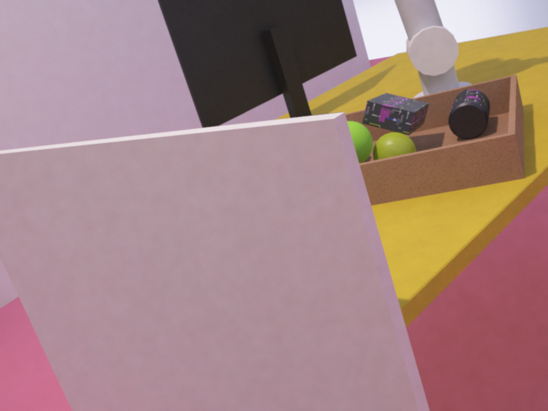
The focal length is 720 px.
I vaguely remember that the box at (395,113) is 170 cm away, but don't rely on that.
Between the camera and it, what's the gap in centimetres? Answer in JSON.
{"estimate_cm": 131.2}
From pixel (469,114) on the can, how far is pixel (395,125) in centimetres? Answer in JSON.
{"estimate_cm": 16.2}
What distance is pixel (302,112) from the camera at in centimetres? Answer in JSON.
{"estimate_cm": 187.9}
